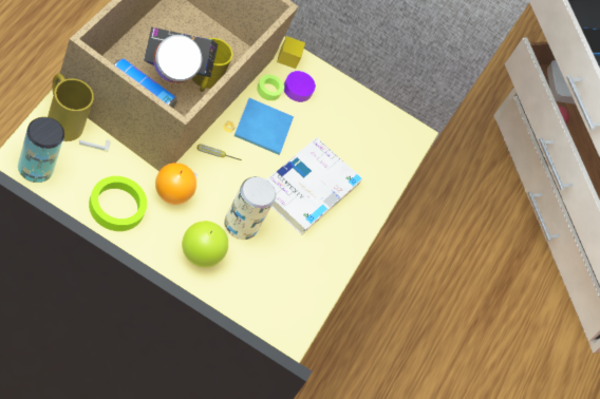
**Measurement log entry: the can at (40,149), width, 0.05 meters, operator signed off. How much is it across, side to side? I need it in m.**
0.05

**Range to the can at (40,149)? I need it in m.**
1.98

